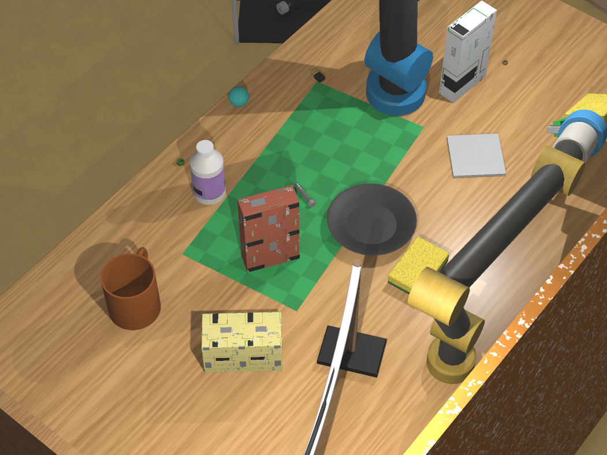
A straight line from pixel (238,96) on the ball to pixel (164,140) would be 0.89 m long.
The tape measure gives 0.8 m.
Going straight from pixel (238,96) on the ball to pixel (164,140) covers 0.8 m.
